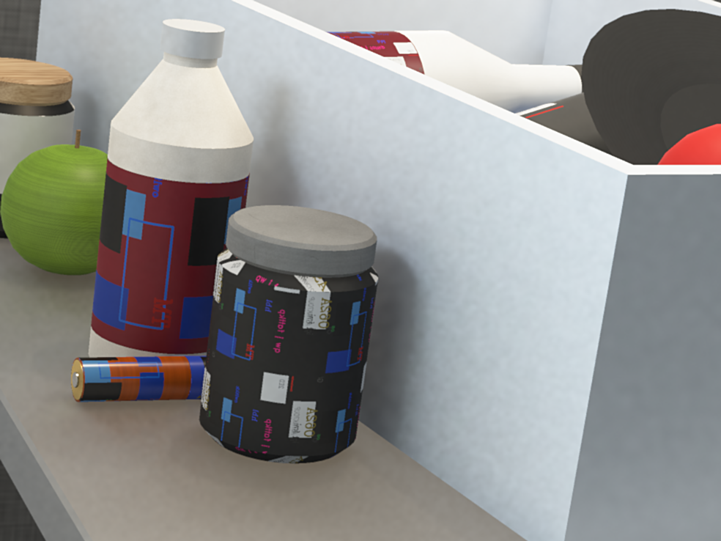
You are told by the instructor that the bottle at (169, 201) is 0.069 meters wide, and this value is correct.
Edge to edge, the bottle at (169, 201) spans 0.069 meters.
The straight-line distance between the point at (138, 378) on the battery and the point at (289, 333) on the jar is 0.101 meters.
